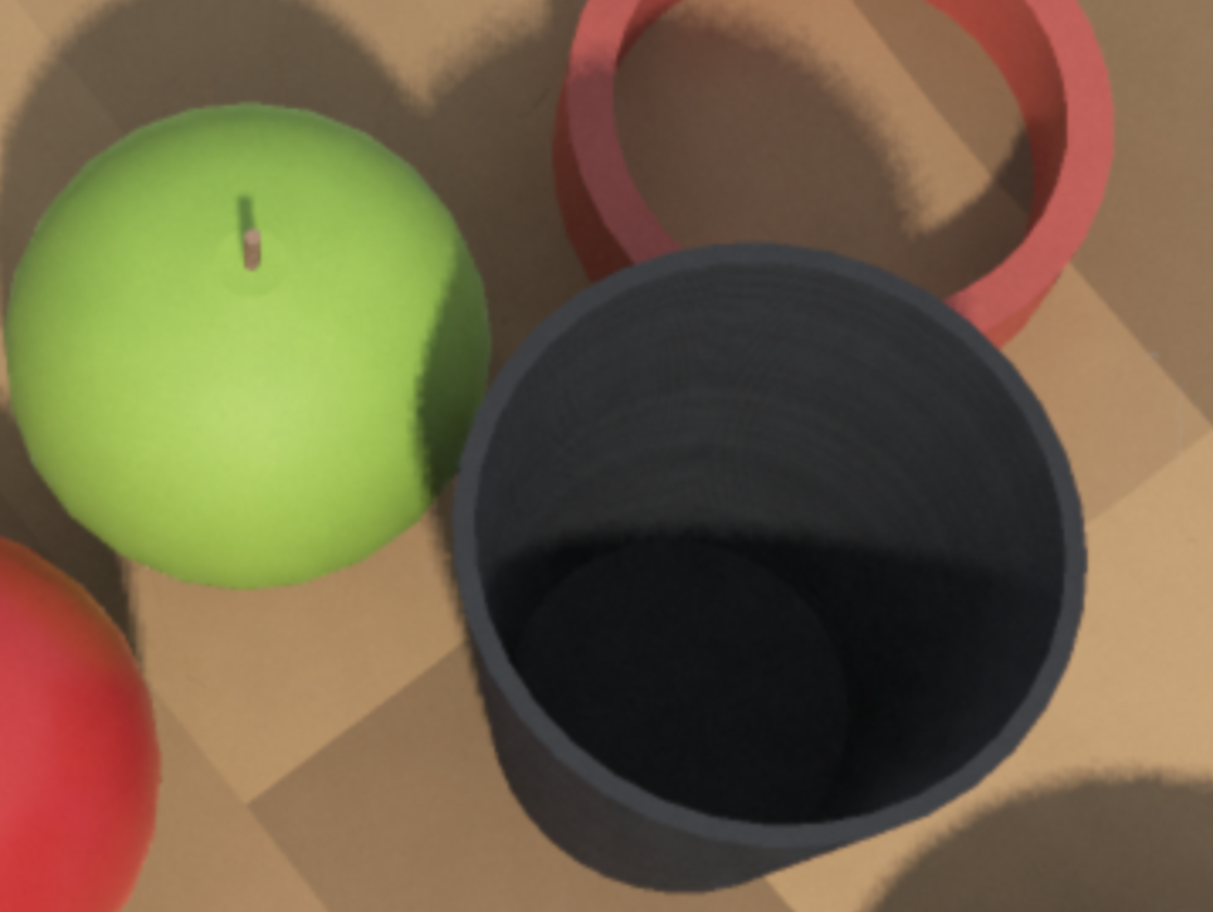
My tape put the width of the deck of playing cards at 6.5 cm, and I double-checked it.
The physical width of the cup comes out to 8.8 cm.
